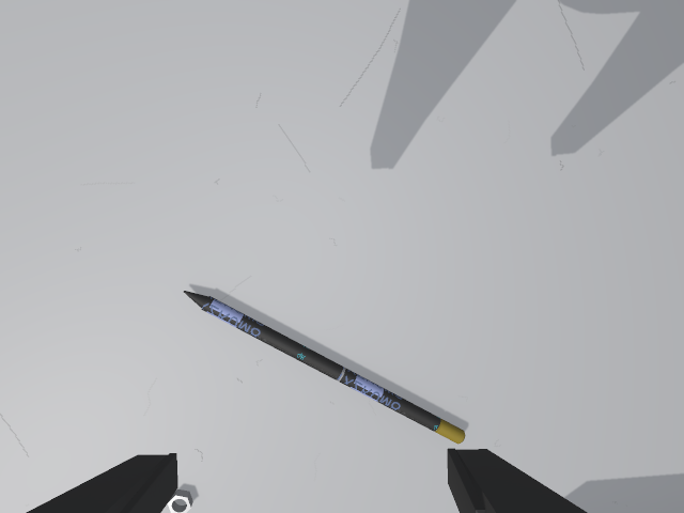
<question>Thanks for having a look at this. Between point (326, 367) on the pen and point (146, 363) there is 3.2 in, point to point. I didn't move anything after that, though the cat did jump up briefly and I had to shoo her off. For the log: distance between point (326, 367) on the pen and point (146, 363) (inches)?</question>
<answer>3.2 in</answer>
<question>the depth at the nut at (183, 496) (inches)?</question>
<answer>9.4 in</answer>
